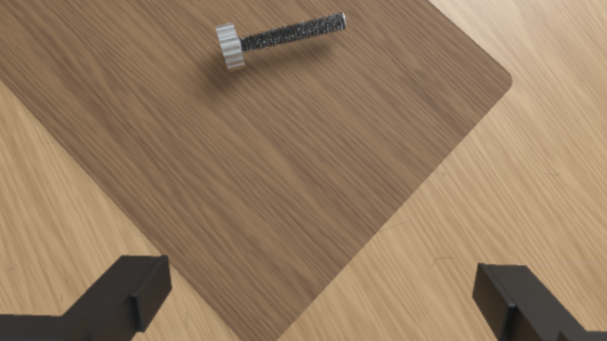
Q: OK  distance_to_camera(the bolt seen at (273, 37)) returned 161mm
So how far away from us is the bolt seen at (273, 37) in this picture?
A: 161mm
